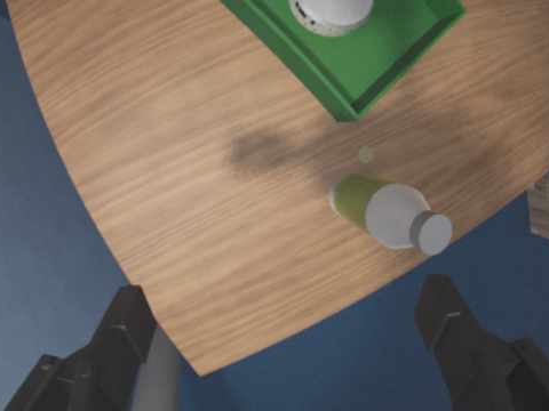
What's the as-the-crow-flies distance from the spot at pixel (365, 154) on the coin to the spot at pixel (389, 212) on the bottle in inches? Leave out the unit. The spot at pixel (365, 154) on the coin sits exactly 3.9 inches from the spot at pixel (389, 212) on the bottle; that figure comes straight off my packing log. 3.9
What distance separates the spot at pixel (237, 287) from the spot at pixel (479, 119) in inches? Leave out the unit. 11.6
